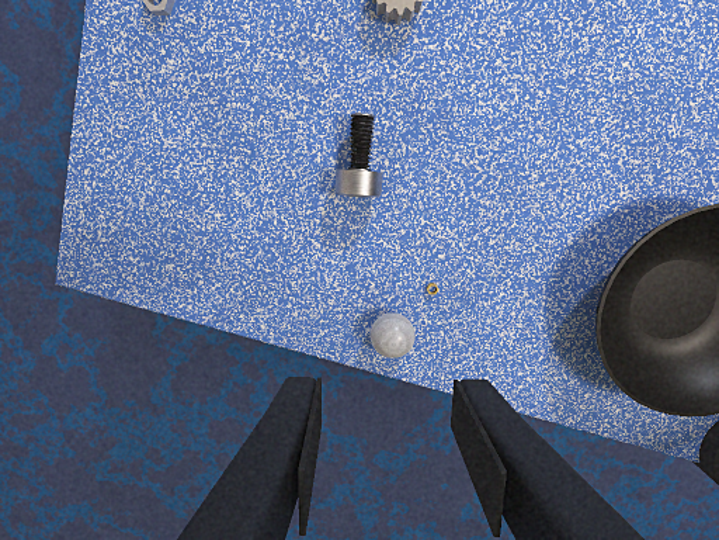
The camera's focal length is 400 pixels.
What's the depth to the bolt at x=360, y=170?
0.302 m
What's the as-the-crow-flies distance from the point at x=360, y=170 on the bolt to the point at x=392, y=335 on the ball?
0.136 m
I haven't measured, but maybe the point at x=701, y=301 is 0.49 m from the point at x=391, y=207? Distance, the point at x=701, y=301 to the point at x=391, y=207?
0.29 m
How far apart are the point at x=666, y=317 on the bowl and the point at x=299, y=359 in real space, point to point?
0.906 m
